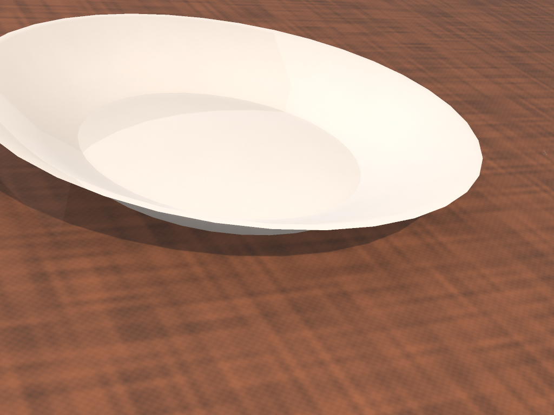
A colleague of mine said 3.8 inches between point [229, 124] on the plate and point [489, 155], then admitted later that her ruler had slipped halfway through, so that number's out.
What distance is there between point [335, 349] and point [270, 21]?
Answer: 11.3 inches
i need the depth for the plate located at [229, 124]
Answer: 14.9 inches
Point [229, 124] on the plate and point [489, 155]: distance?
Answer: 4.3 inches
